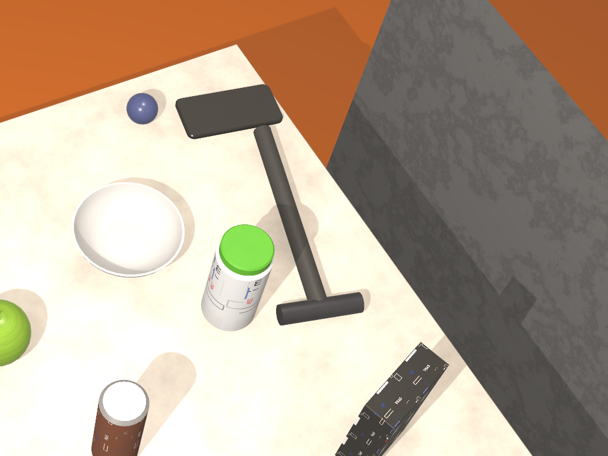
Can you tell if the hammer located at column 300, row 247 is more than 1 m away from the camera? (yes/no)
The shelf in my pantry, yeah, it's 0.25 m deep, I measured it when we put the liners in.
Yes
